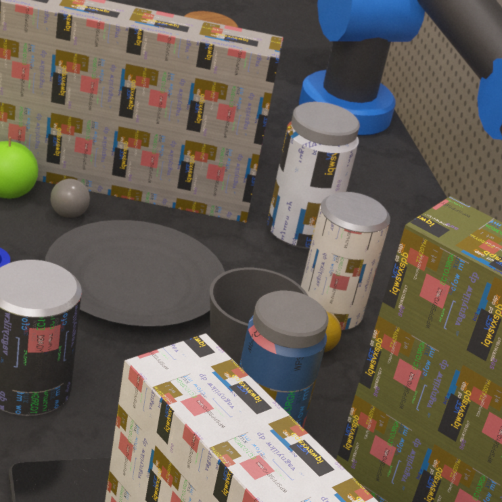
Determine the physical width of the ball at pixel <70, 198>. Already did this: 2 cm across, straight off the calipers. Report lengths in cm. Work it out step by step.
Actual size = 2.0 cm (from the question)
No estimate is needed, so the answer is 2.0 cm.
